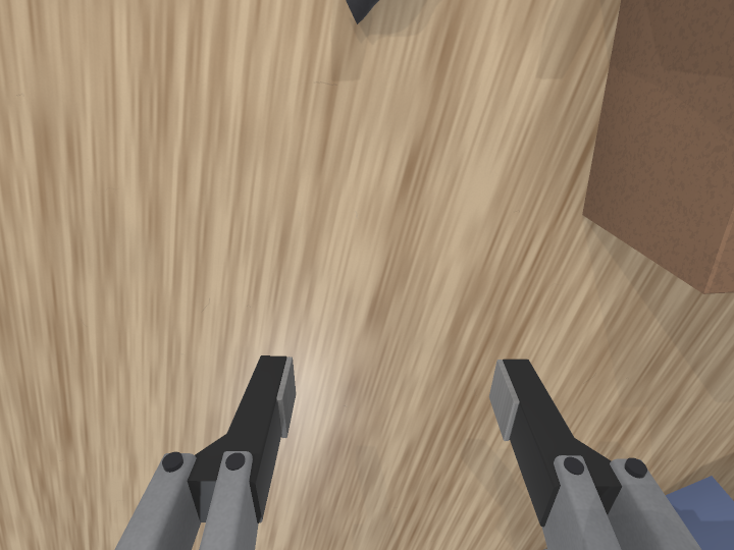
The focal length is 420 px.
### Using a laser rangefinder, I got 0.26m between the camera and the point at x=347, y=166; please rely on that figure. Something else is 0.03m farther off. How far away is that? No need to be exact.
Going by the figure you gave, it's 0.29m.

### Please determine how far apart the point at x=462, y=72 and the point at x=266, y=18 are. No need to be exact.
0.11m

